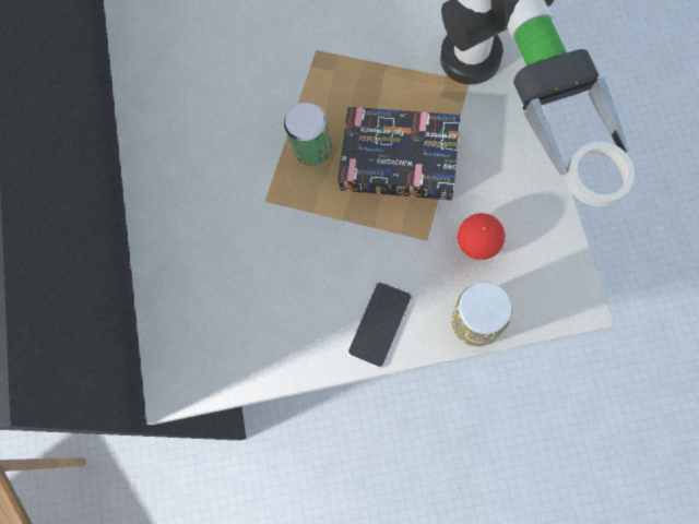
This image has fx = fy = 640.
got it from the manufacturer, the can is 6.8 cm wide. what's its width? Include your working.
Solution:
Actual size = 6.8 cm, as given
So the width is 6.8 cm.
